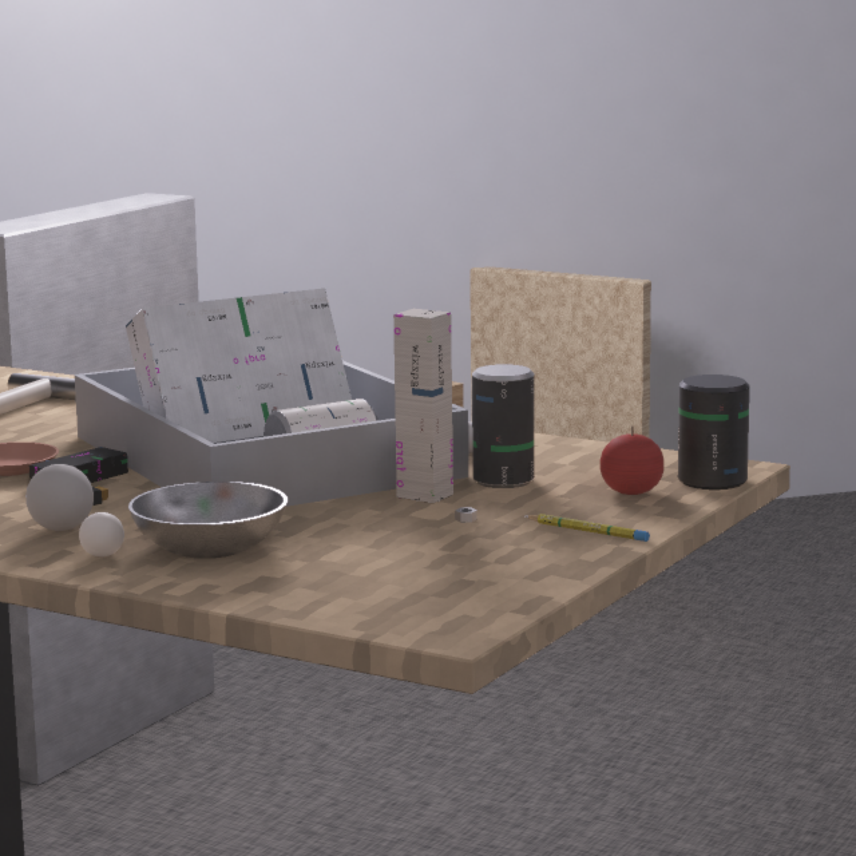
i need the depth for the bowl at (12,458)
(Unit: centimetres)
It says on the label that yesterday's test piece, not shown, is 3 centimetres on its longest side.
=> 240 centimetres
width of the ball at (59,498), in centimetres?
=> 7 centimetres
